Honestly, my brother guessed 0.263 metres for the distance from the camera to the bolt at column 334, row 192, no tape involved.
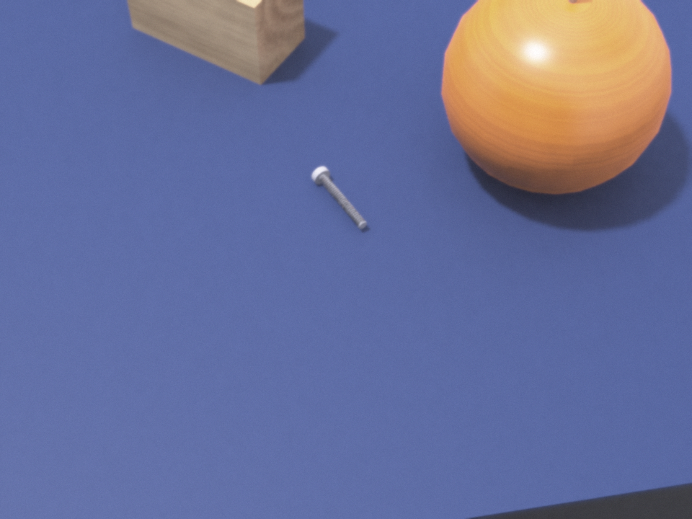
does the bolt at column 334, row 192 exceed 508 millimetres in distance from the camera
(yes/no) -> No
